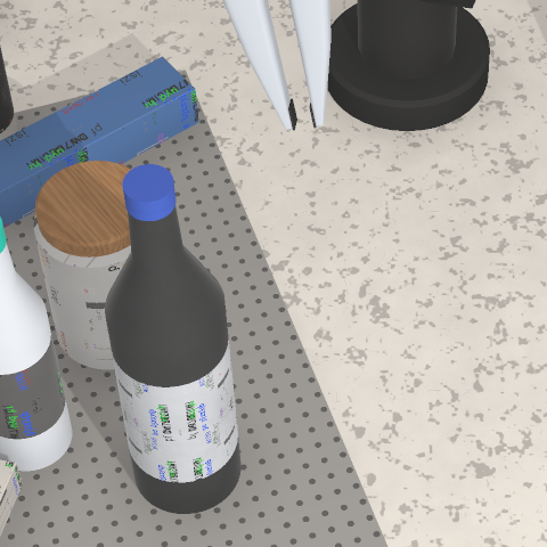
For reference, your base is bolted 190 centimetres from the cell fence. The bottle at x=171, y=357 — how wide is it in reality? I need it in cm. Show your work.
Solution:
Distance ≈ 119.5 cm
Opposite edges: (110, 345), (227, 332)
Span in pixels = √((227 - 110)² + (345 - 332)²) = 118 px
Focal length ≈ 1890 px
Real span = distance × span in pixels / focal length = 119.5 × 118 / 1890 = 7.5 cm
